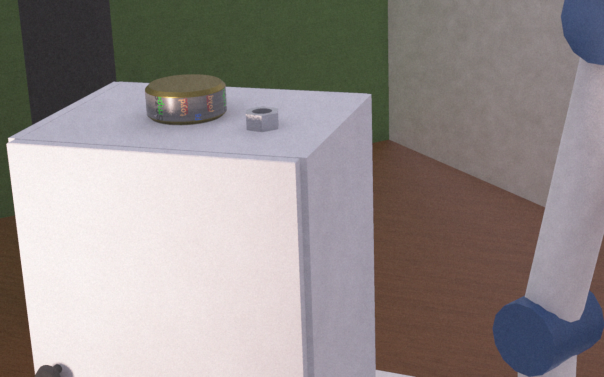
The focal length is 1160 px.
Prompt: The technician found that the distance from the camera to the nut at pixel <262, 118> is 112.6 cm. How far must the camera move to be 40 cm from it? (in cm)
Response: 72.6 cm

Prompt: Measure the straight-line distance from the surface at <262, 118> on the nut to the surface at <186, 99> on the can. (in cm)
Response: 8.3 cm

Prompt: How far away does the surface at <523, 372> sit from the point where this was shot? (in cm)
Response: 138.1 cm

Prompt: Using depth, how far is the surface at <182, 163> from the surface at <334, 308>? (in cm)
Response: 22.7 cm

